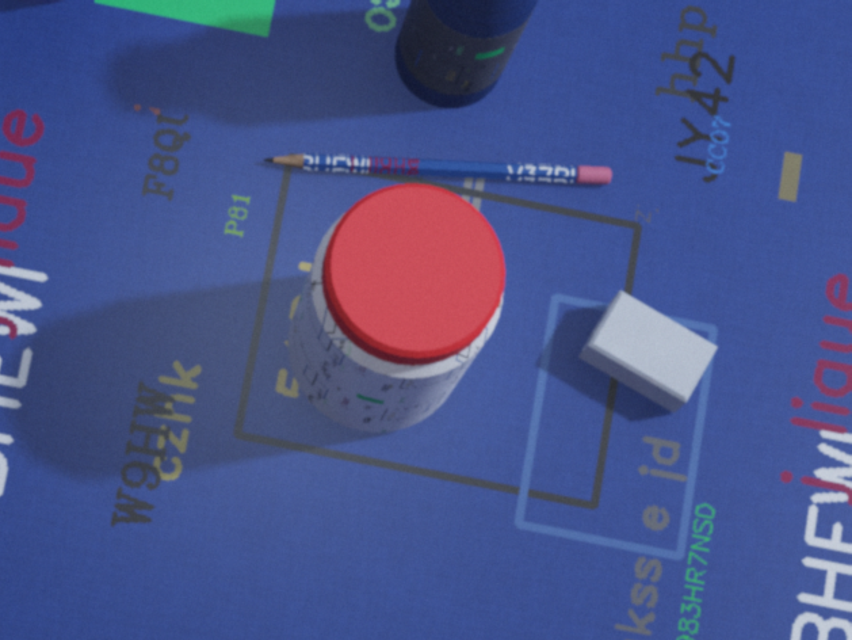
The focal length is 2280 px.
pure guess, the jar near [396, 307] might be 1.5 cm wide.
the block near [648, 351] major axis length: 4.6 cm
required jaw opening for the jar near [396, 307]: 7 cm
